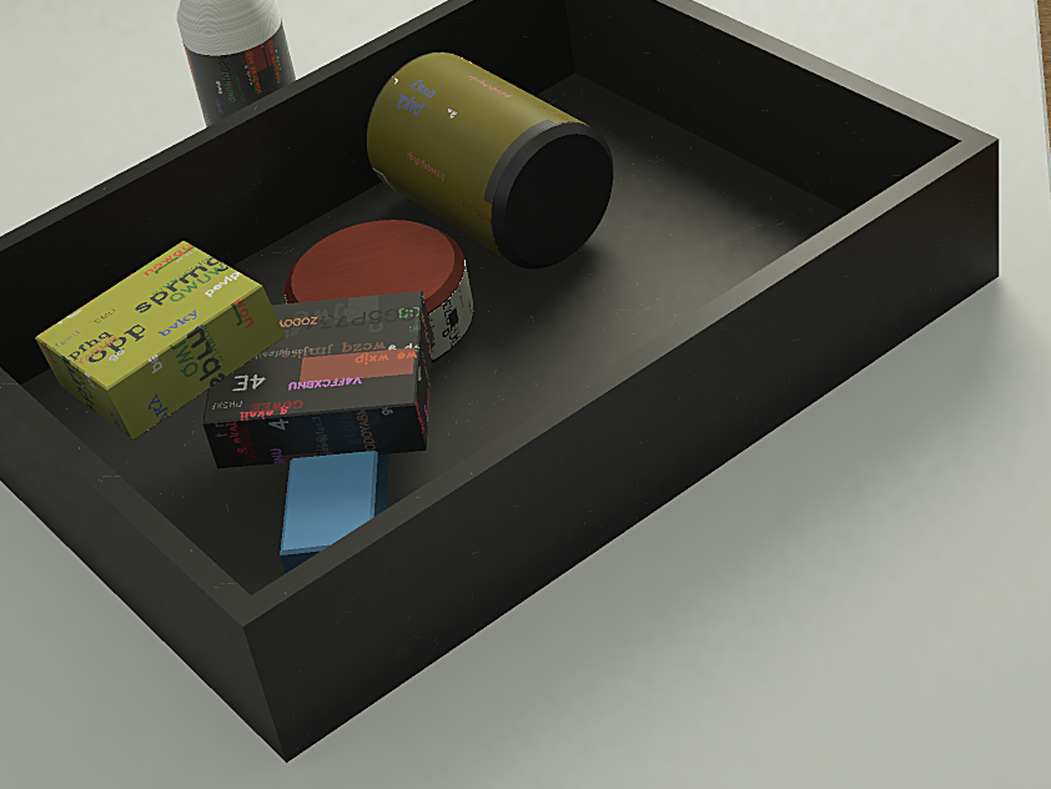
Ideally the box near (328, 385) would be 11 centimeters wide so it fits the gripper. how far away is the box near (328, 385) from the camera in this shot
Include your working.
True size ≈ 9.5 cm
Edges: (208, 389), (429, 370)
Size in pixels = sqrt((429 - 208)^2 + (389 - 370)^2) = 222 px
Focal length ≈ 2150 px
Depth = focal length * true size / size in pixels = 2150 * 9.5 / 222 = 92.0 cm
